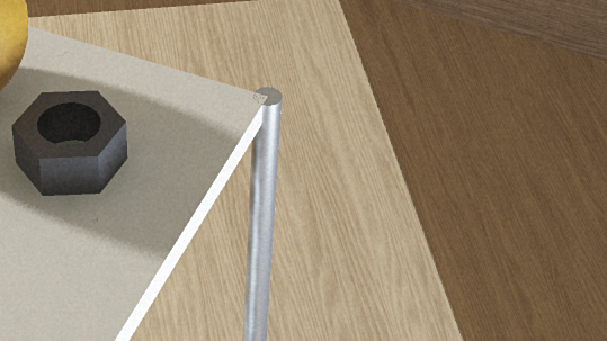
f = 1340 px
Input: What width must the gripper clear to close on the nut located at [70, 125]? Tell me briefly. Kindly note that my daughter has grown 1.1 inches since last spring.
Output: Maybe 1.4 inches.
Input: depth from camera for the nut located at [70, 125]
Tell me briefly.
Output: It's 17.8 inches away.
